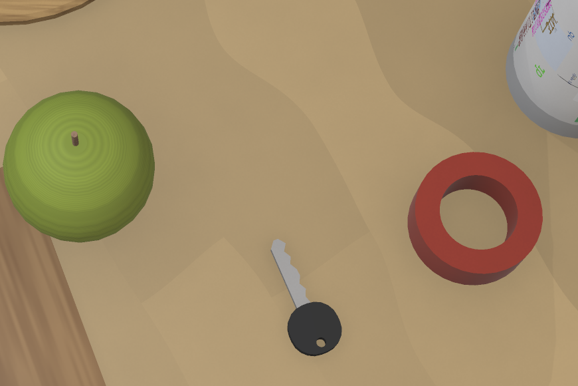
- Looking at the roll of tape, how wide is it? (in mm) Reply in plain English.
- Width-wise, the roll of tape comes in at 52mm.
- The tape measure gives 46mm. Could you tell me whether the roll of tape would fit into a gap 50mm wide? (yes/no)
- Yes
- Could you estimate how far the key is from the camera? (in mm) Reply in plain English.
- The depth of the key is 541mm.
